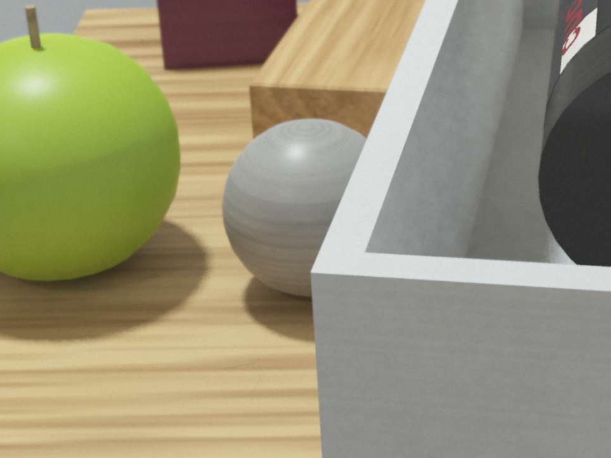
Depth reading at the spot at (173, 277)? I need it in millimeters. Estimated at 372 mm.
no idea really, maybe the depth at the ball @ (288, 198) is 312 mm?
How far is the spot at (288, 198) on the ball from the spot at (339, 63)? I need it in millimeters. Close to 95 mm.
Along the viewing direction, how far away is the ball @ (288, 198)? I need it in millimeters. The ball @ (288, 198) sits about 335 mm away.
